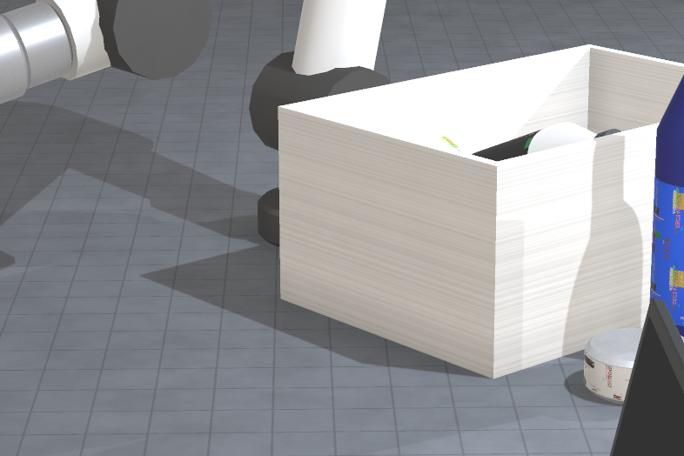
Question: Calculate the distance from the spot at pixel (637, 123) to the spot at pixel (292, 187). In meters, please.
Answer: 0.37 m.

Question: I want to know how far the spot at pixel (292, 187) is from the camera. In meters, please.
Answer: 1.81 m.

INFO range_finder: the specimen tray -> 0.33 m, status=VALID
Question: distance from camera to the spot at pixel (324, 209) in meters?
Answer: 1.78 m.

